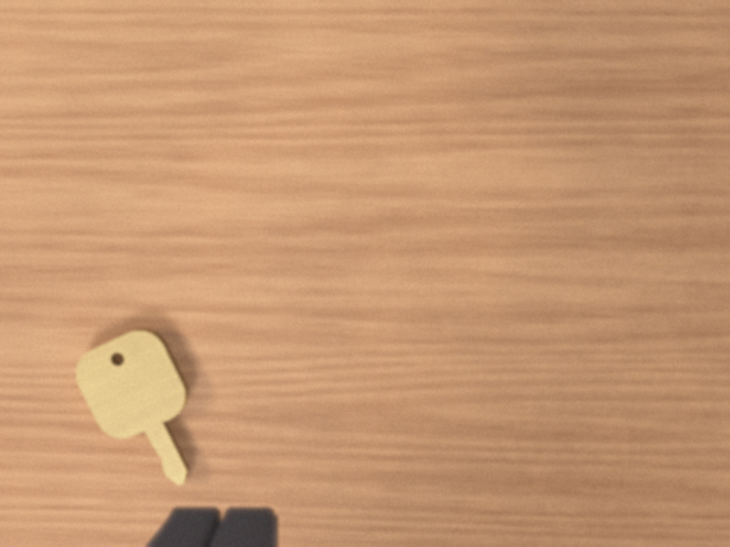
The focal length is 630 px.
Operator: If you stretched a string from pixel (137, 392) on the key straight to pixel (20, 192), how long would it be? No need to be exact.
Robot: Approximately 7 cm.
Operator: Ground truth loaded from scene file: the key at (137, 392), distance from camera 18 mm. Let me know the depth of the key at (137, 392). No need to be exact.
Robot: 18 mm can't be right. It looks like about 18 cm.
